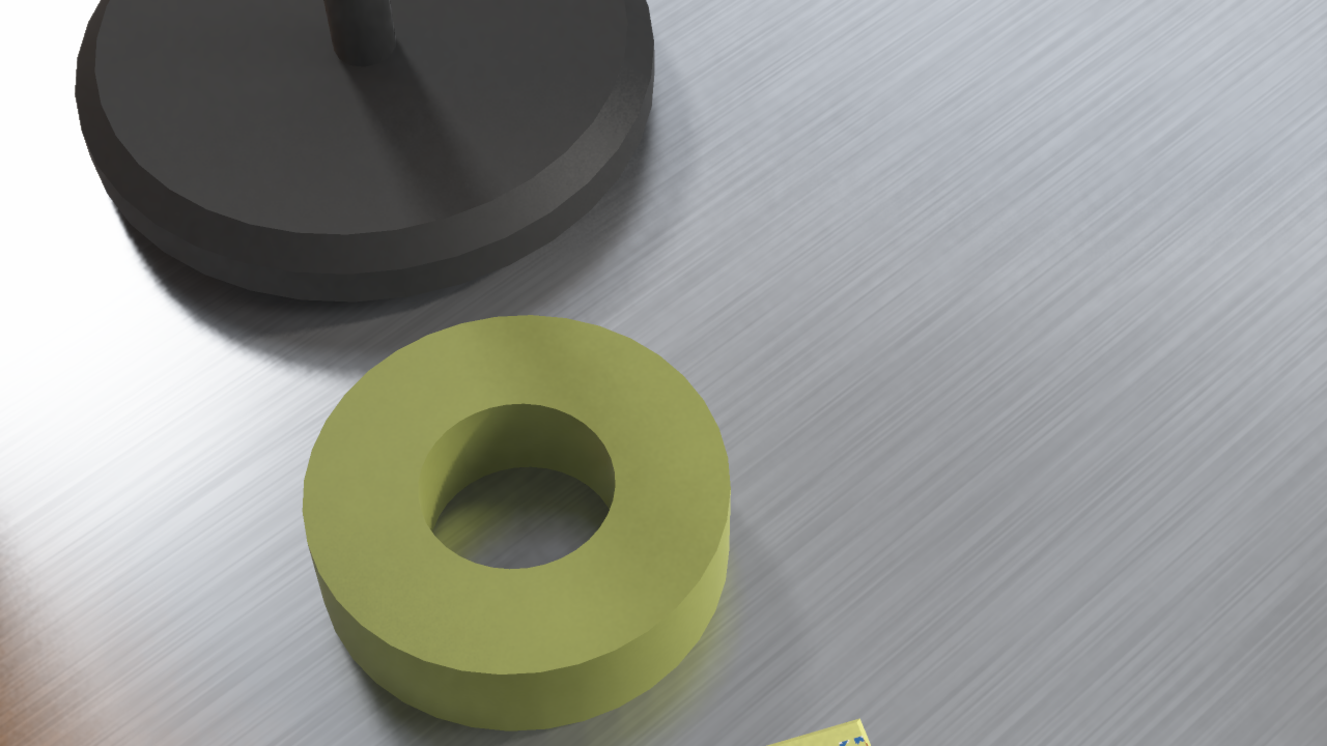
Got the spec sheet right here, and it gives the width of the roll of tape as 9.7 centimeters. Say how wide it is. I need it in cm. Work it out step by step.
True span = 9.7 cm, as given
So the width is 9.7 cm.
